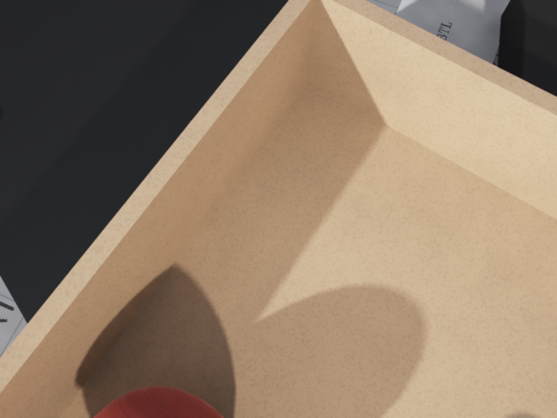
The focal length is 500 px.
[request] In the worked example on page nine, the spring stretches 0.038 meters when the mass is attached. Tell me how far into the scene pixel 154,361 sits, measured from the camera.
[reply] 0.246 meters.
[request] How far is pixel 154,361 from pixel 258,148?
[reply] 0.125 meters.
